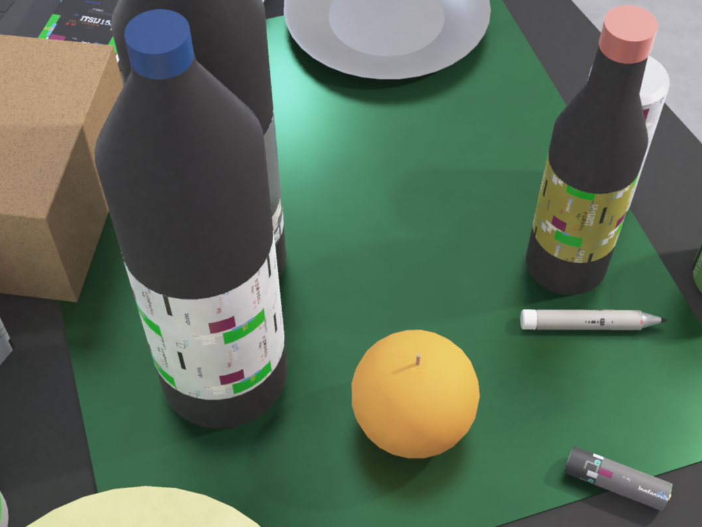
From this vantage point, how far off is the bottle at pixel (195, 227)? Roughly 0.545 metres.
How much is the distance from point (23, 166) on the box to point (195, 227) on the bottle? Roughly 0.236 metres.
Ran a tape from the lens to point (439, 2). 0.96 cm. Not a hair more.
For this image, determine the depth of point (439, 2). About 0.963 metres, going by the photo. Is 0.96 cm a typo?
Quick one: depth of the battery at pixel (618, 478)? Roughly 0.682 metres.
